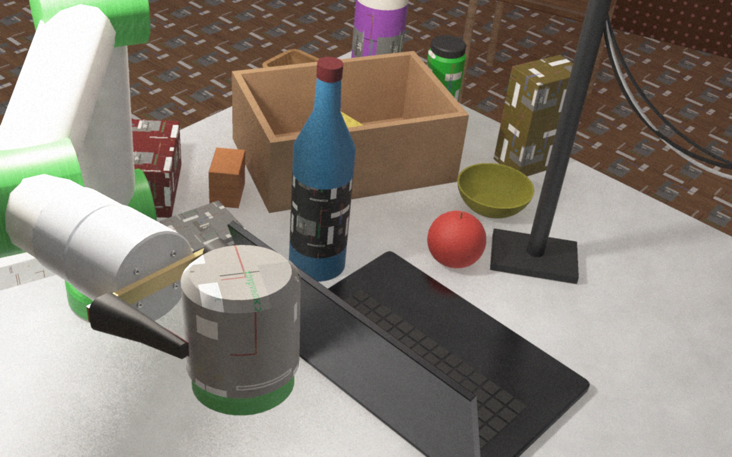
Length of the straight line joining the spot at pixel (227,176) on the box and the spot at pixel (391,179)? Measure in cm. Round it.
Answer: 24
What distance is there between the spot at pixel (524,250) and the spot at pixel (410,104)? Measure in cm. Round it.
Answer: 36
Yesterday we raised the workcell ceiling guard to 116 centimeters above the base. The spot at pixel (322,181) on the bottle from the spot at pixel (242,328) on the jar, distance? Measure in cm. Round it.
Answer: 54
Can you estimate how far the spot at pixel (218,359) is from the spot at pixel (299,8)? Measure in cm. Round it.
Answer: 325
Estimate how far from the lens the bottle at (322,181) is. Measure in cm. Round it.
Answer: 110
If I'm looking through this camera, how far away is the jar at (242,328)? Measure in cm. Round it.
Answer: 58
